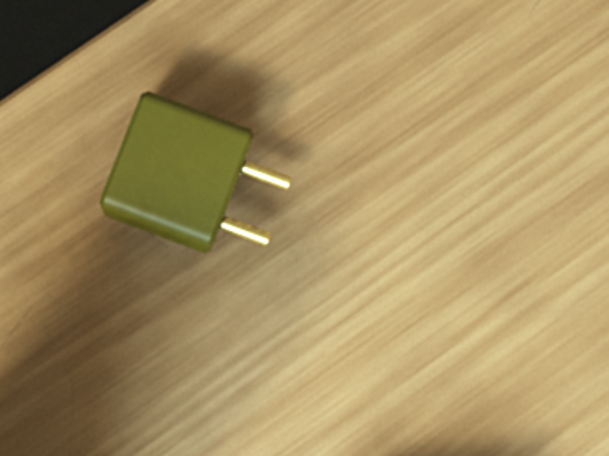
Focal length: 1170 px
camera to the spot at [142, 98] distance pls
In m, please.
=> 0.354 meters
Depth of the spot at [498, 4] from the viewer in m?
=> 0.397 meters
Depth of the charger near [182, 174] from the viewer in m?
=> 0.352 meters
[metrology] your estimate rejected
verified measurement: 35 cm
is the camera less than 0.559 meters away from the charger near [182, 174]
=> Yes
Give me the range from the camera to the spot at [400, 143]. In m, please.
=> 0.385 meters
